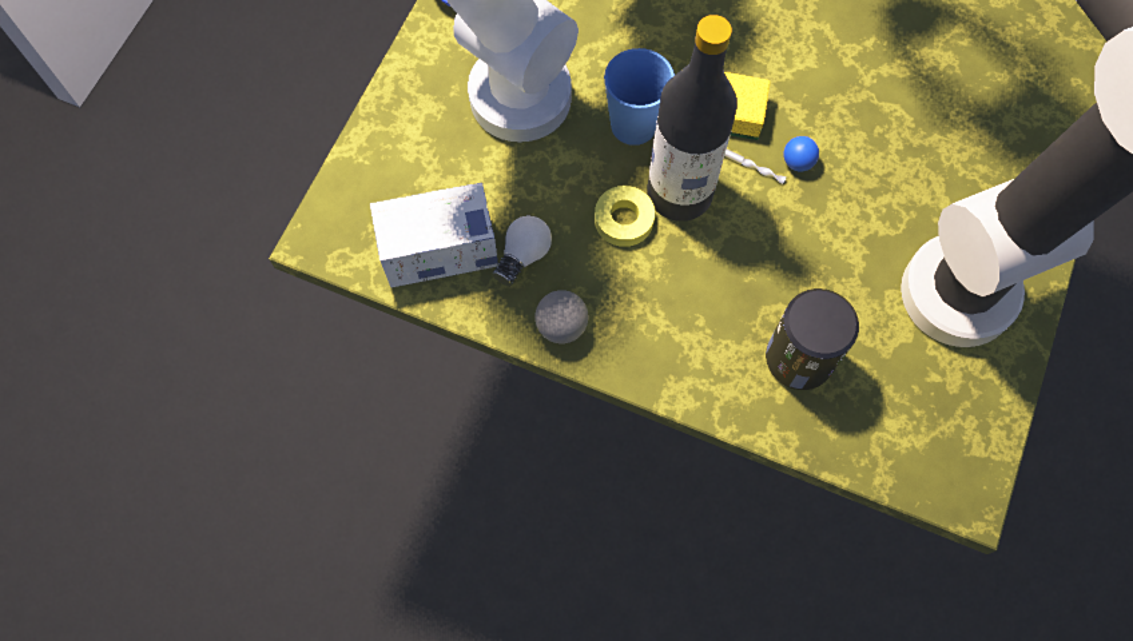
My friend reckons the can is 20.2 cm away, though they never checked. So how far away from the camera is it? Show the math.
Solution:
Actual span ~ 7.0 cm
Edge pixels: (779, 321), (843, 356)
Span in pixels = sqrt((843 - 779)**2 + (356 - 321)**2) = 73 px
Focal length ~ 1060 px
Depth = focal length * actual span / span in pixels = 1060 * 7.0 / 73 = 101.6 cm
